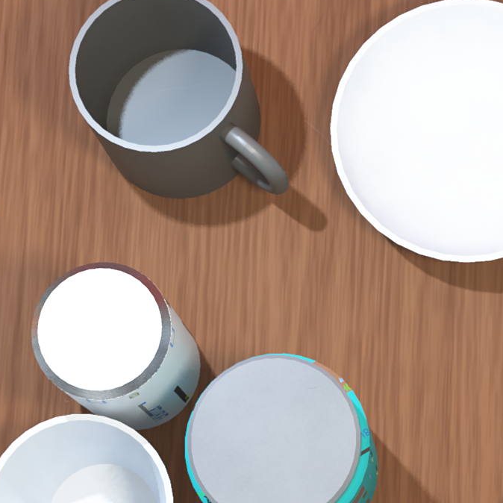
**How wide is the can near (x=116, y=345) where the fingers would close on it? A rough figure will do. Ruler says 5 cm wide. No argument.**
5 cm

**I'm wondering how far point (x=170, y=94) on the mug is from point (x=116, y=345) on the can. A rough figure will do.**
Straight line: 15 cm.

